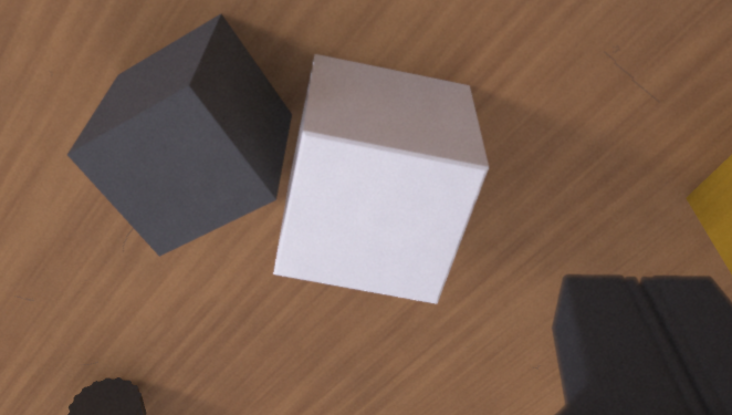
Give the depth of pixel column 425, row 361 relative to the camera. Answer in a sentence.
Pixel column 425, row 361 has a depth from the camera of 25 cm.
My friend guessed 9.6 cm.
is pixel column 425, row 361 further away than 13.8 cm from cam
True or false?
true
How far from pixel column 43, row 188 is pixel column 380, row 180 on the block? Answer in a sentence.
As the crow flies, pixel column 380, row 180 on the block to pixel column 43, row 188 is 10.7 cm.
